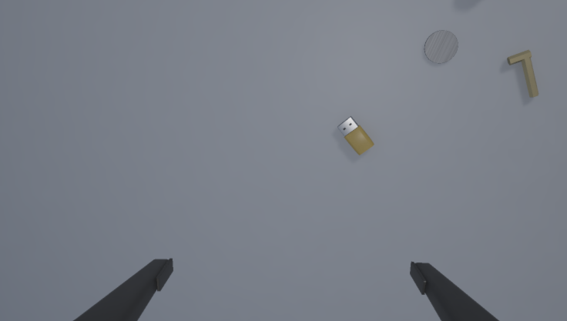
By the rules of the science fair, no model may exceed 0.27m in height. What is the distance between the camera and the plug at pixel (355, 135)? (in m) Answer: Roughly 0.325m.
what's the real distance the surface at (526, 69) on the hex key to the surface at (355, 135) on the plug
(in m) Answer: They're about 0.142m apart.
